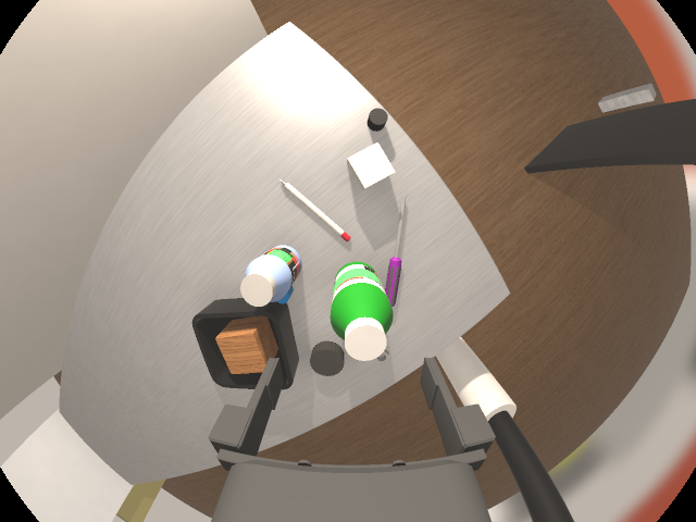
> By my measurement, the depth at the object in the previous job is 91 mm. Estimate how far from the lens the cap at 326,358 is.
311 mm
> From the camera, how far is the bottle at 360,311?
189 mm
